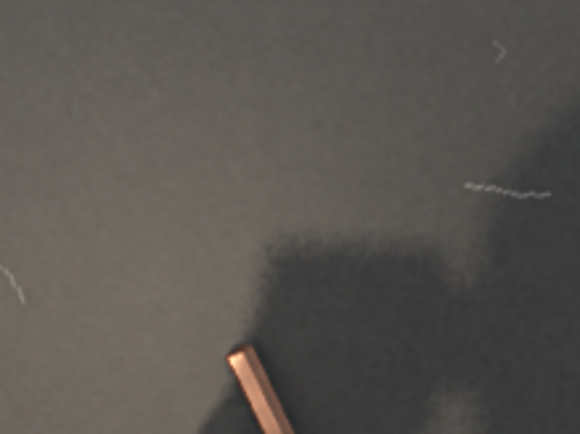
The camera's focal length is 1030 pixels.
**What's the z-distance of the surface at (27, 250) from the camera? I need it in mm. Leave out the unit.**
165

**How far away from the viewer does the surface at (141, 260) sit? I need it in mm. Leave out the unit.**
163

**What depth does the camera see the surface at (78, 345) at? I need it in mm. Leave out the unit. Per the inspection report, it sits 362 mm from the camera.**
362

